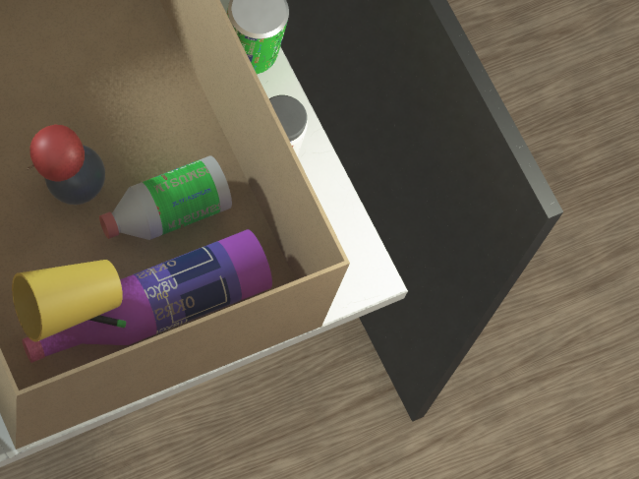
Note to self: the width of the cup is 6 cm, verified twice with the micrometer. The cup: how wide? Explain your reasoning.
Real span ~ 6.0 cm (from the question)
There's nothing to calculate: the width is 6.0 cm.
